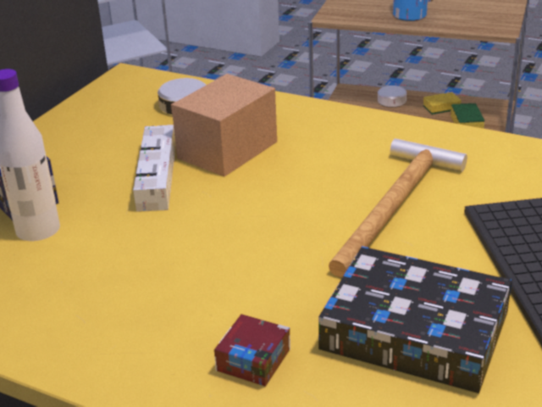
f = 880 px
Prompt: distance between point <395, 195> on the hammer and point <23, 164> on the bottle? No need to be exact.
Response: About 49 cm, straight-line.

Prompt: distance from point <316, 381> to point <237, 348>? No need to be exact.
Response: roughly 9 cm

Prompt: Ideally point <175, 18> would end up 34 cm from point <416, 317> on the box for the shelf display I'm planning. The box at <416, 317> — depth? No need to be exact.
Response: Roughly 95 cm.

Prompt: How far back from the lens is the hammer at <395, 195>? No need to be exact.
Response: Estimated at 120 cm.

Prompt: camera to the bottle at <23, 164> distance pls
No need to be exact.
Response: 112 cm from the camera.

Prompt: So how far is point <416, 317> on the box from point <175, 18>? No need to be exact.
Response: My estimate is 315 cm.

